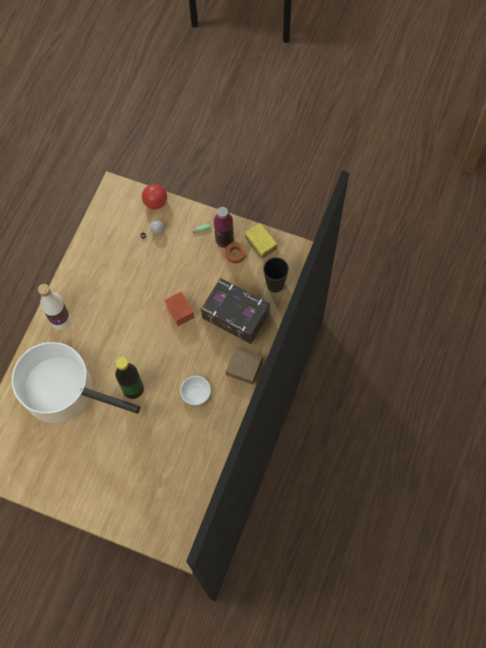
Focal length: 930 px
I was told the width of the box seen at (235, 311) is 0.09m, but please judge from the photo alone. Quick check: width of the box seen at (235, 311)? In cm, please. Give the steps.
Distance from the camera ≈ 260.8 cm
Edge pixels: (208, 296), (262, 324)
Apparent span = √((262 - 208)² + (324 - 296)²) = 61 px
Physical span = distance from the camera · apparent span / focal length = 260.8 · 61 / 930 = 17.1 cm
